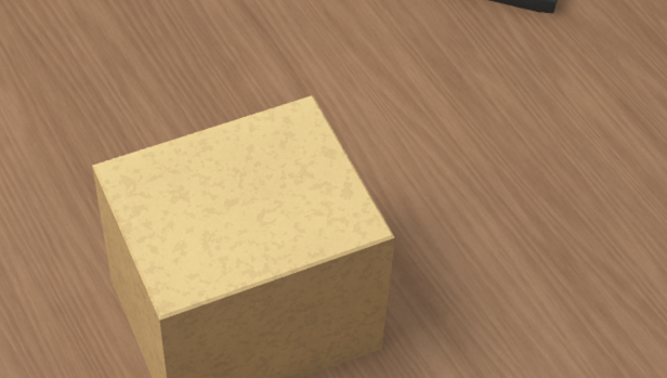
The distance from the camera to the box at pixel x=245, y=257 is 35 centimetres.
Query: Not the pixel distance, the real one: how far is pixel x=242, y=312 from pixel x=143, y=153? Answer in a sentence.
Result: I get 5.1 centimetres.
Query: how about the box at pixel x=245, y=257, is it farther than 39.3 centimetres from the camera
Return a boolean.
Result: false
